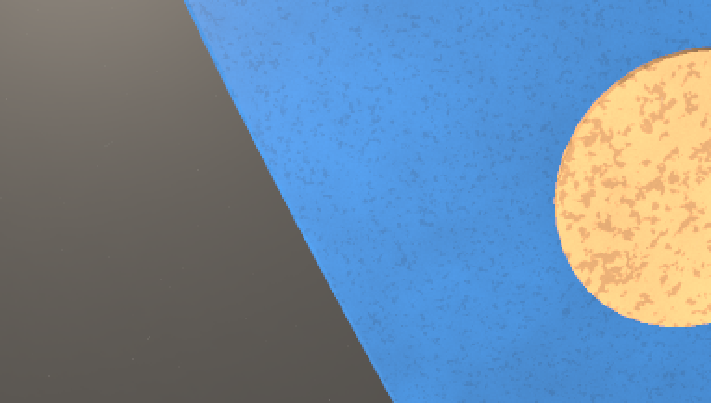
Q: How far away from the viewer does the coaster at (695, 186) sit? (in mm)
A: Roughly 255 mm.
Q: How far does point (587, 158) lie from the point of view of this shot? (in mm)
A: Estimated at 254 mm.
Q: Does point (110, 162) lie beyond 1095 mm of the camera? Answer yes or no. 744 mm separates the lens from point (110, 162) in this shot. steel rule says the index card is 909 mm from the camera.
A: no
